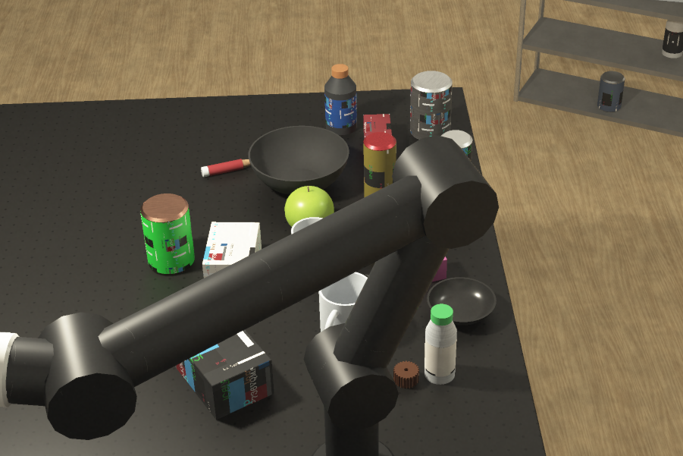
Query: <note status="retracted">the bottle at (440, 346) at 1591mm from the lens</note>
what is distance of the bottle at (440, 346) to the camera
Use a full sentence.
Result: The scene depth at the bottle at (440, 346) is 1642mm.
